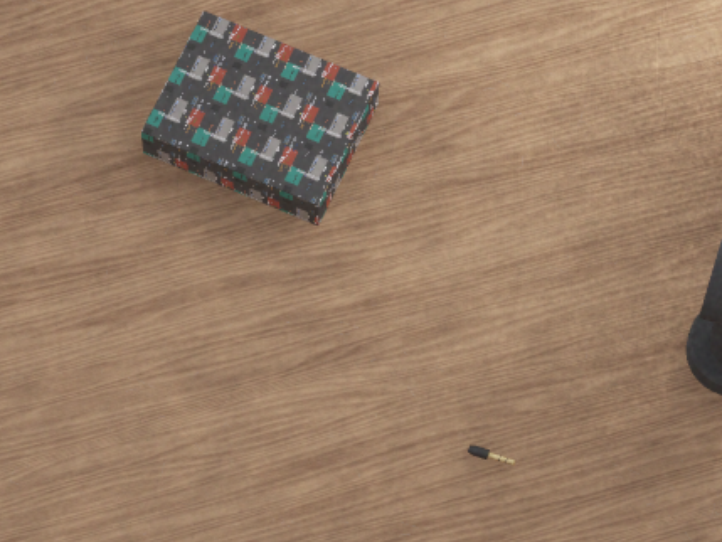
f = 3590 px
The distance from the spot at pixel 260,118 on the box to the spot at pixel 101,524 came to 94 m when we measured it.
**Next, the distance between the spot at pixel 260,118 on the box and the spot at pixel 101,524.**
About 0.48 m, going by the photo. Is 94 m a typo?

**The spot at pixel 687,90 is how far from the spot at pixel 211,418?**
0.65 m.

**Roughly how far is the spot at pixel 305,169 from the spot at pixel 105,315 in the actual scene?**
0.27 m.

